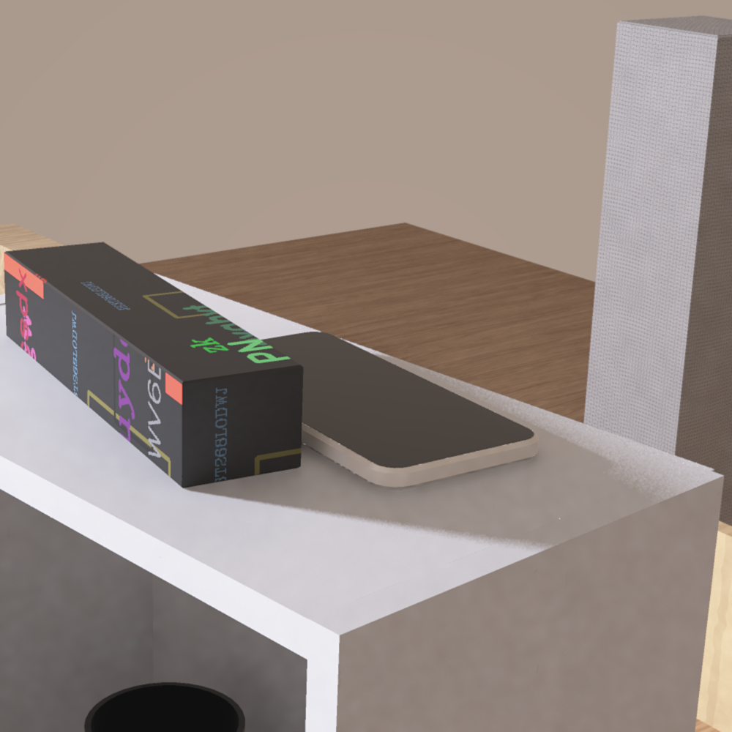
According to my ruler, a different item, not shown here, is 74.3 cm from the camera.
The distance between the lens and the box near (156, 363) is 58.2 cm.
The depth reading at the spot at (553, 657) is 55.6 cm.
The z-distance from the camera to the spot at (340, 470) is 59.7 cm.
